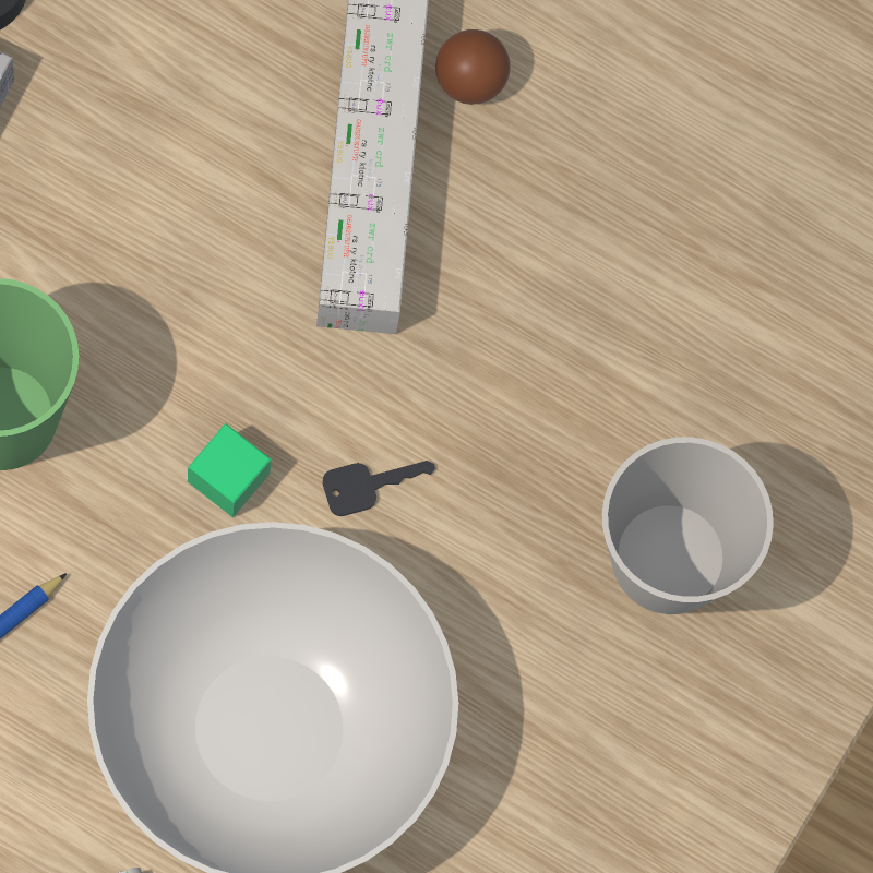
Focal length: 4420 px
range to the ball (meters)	2.33
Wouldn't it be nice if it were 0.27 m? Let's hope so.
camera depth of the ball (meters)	2.33
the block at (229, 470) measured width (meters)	0.03
